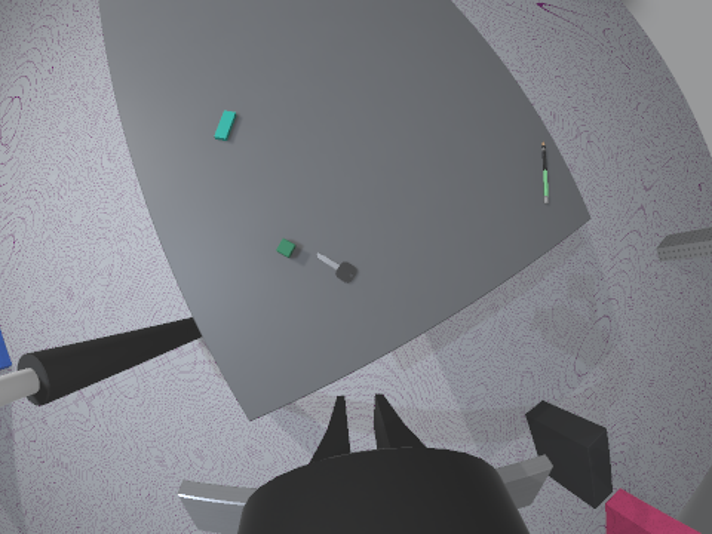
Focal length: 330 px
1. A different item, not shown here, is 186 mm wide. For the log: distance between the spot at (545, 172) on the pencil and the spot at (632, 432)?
2397 mm
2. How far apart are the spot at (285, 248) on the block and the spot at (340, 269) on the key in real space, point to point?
74 mm
